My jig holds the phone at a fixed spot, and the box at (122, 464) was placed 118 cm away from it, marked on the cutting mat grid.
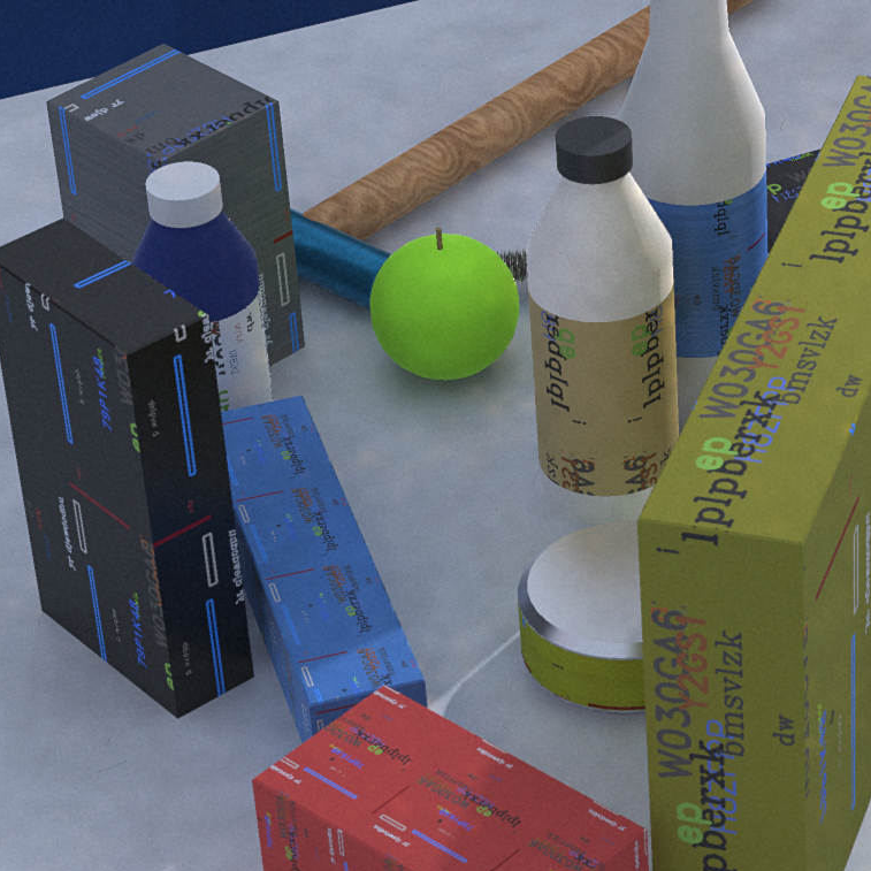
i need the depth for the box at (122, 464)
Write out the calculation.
Distance from the camera = 118.0 cm (as stated)
No estimate is needed, so the answer is 118.0 cm.
